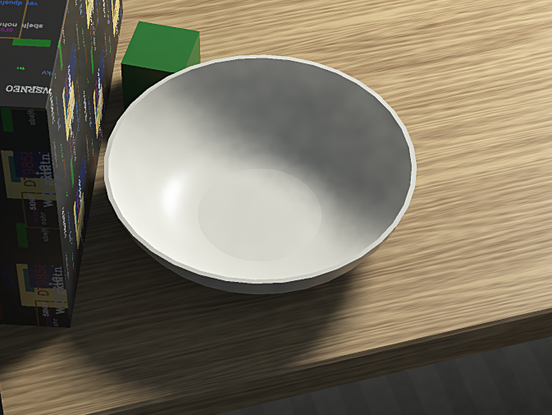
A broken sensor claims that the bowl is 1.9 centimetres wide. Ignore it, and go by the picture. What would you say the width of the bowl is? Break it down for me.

Depth ≈ 119.2 cm
Opposite edges: (104, 174), (415, 174)
Apparent size = 415 - 104 = 311 px
Focal length ≈ 1910 px
Actual size = depth * apparent size / focal length = 119.2 * 311 / 1910 = 19.4 cm
